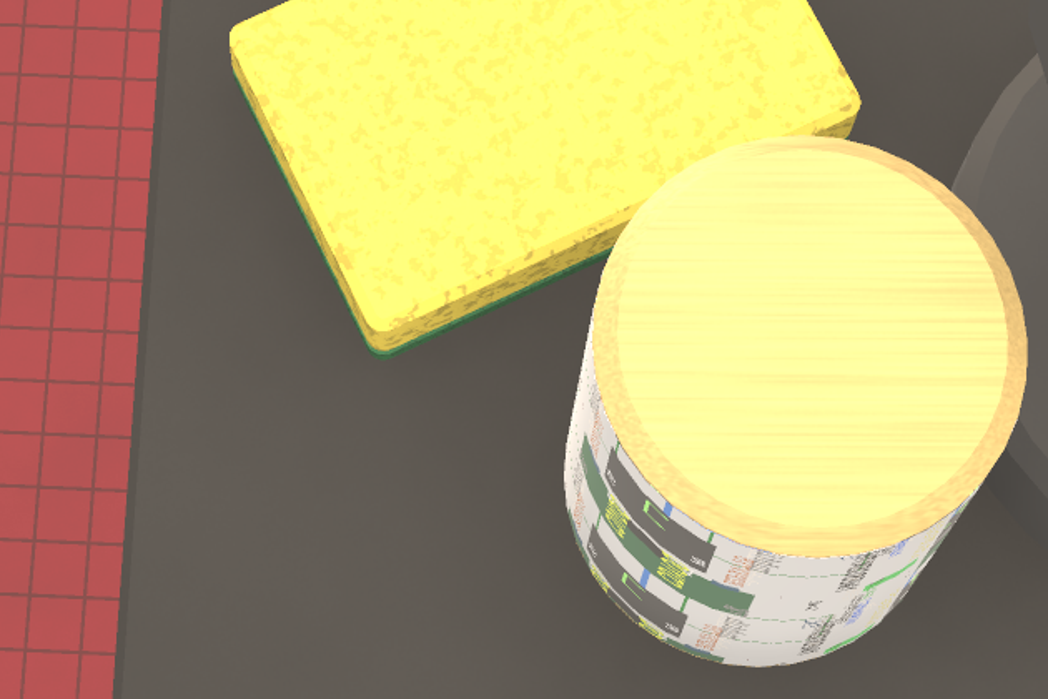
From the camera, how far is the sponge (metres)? 0.703
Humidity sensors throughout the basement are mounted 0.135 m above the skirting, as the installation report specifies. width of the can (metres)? 0.072
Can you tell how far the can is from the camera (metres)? 0.593
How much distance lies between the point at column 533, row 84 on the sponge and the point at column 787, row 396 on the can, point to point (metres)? 0.127
